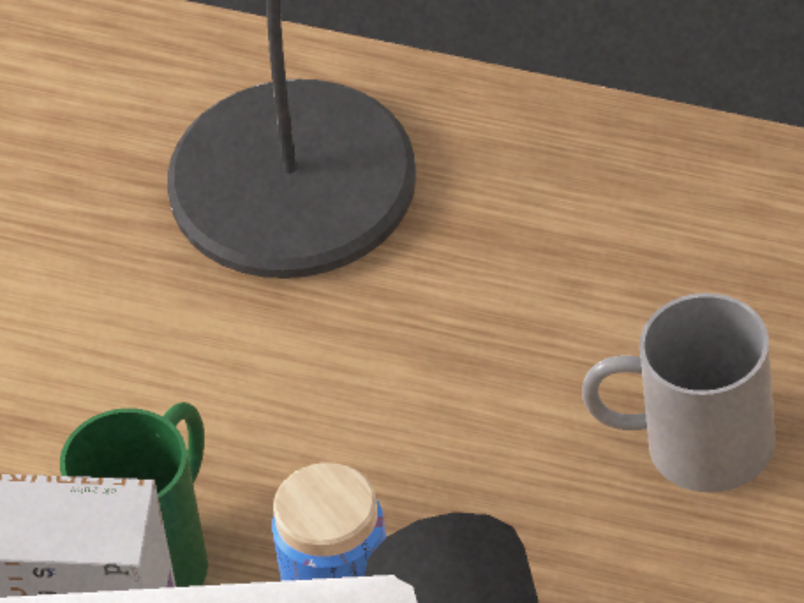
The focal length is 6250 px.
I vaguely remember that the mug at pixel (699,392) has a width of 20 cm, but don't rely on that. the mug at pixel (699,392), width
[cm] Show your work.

Distance from the camera ~ 371.3 cm
Edges: (641, 331), (770, 459)
Size in pixels = sqrt((770 - 641)**2 + (459 - 331)**2) = 182 px
Physical size = distance from the camera * size in pixels / focal length = 371.3 * 182 / 6250 = 10.8 cm
